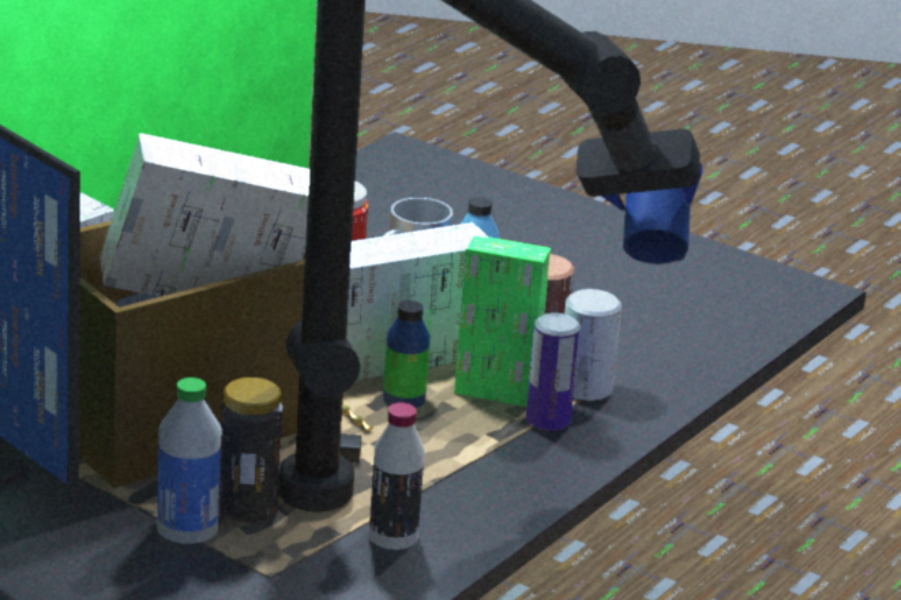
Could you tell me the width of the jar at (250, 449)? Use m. 0.06 m
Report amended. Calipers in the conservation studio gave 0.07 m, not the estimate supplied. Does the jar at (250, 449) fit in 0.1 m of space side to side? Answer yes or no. yes
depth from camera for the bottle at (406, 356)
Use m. 3.49 m
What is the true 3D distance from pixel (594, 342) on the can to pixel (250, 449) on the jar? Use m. 0.56 m
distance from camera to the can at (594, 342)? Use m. 3.52 m
